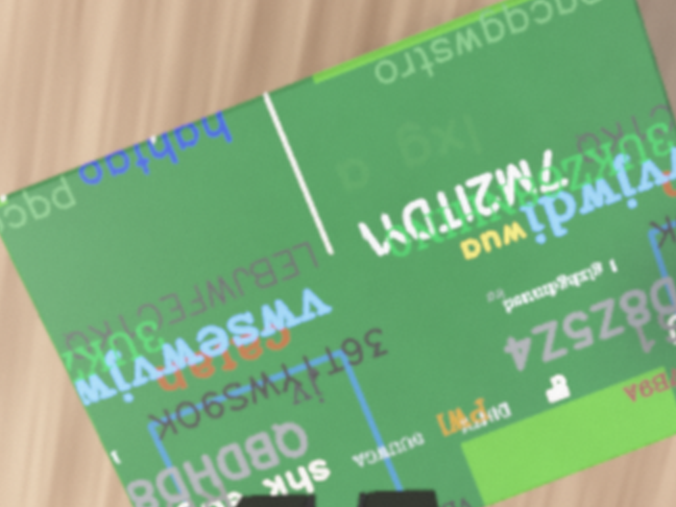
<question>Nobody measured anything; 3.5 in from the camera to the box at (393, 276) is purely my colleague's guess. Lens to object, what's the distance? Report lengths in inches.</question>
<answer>4.9</answer>
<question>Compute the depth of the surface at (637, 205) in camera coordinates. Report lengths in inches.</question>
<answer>4.8</answer>
